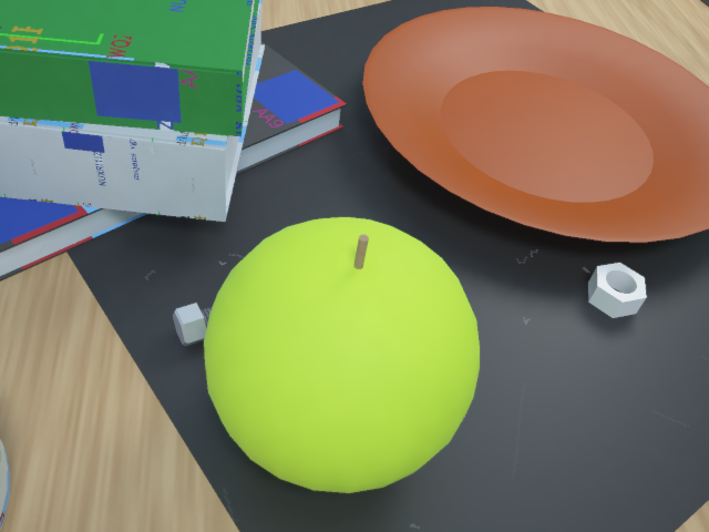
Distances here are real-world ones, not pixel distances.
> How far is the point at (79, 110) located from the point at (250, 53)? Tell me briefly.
The distance is about 7.7 cm.
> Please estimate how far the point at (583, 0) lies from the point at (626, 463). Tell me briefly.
Roughly 35 cm in a straight line.
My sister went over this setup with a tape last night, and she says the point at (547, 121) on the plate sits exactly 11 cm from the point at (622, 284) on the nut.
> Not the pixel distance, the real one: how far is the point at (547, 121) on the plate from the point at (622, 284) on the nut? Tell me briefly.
No need to estimate: it's 11 cm.
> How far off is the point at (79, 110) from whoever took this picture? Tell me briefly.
That's 24.1 cm.
